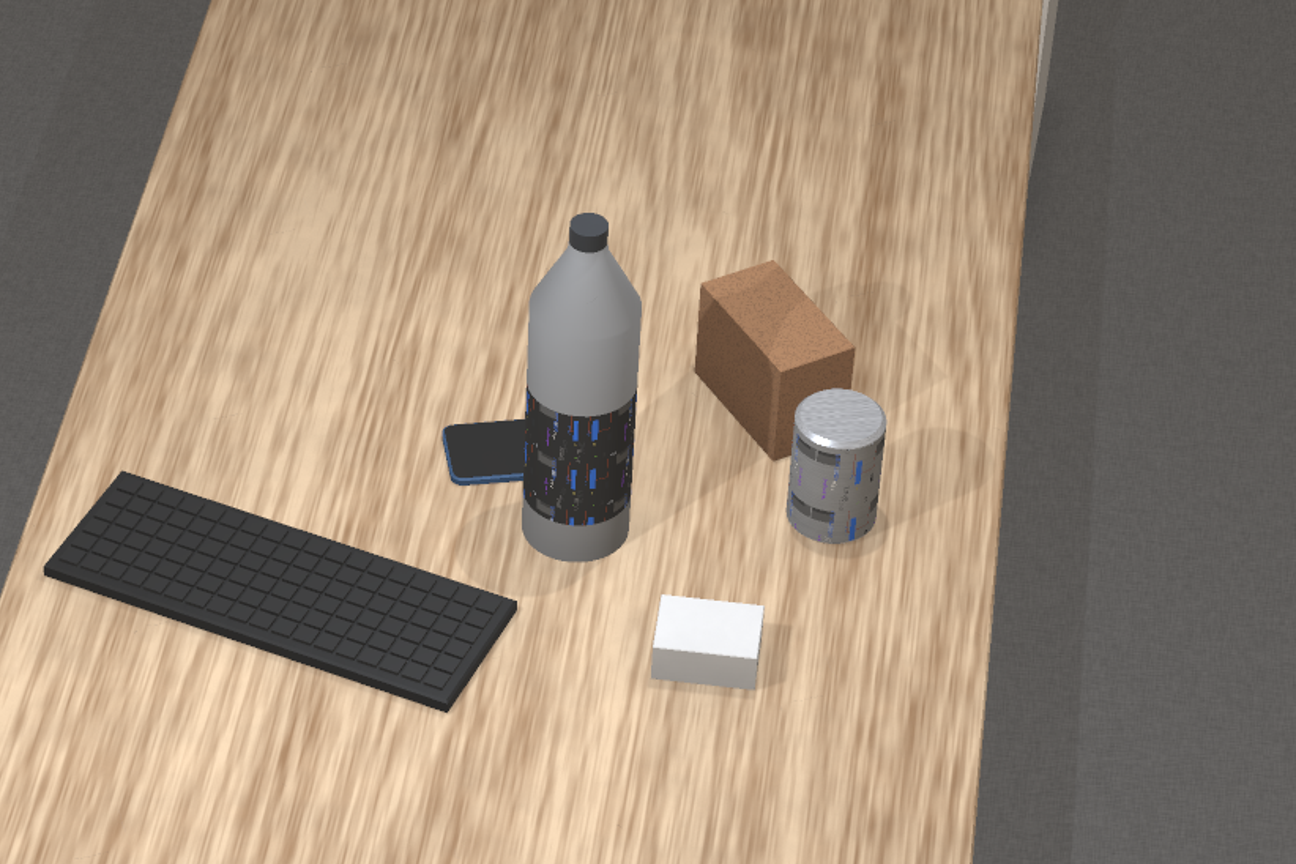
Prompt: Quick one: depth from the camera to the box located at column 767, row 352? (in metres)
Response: around 3.32 m

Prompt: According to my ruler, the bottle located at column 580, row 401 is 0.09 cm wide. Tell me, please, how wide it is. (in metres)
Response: 0.09 cm can't be right. It looks like about 0.09 m.

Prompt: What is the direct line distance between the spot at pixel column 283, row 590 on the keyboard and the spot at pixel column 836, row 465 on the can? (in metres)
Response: around 0.45 m

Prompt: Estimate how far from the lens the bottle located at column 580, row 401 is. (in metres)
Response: around 3.16 m

